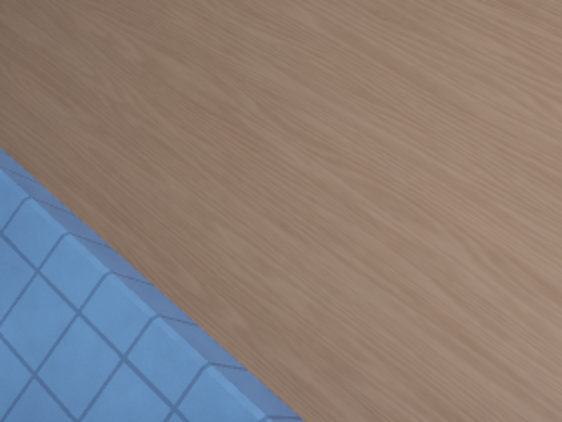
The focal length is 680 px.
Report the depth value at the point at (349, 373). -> 0.886 metres
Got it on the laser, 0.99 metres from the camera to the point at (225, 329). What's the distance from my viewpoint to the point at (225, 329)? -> 0.99 metres
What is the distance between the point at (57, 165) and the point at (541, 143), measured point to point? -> 0.814 metres
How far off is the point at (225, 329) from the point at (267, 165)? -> 0.253 metres
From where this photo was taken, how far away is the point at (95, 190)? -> 1.176 metres
